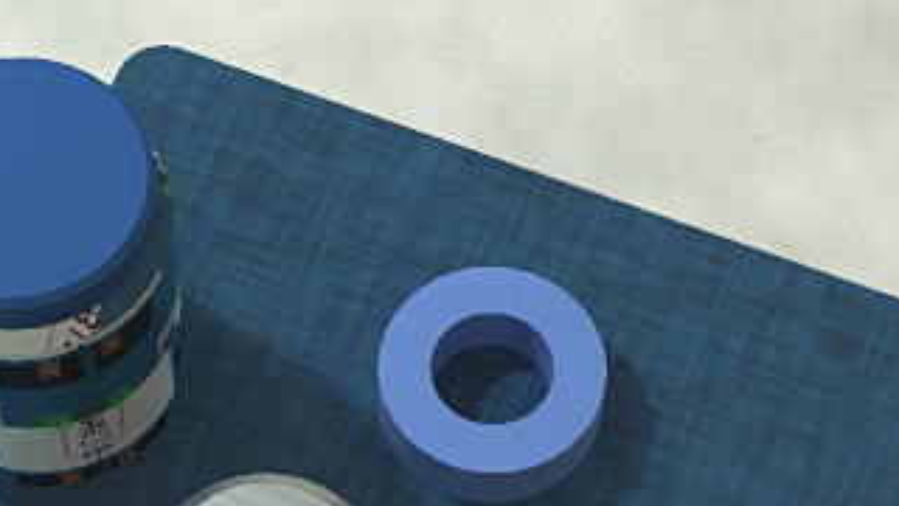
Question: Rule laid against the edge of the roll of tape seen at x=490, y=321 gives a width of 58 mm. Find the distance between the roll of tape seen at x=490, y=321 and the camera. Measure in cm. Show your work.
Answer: Real size = 5.8 cm, as given
Edges: (377, 385), (605, 385)
Apparent size = 605 - 377 = 228 px
Focal length ~ 3440 px
Depth = focal length * real size / apparent size = 3440 * 5.8 / 228 = 87.5 cm
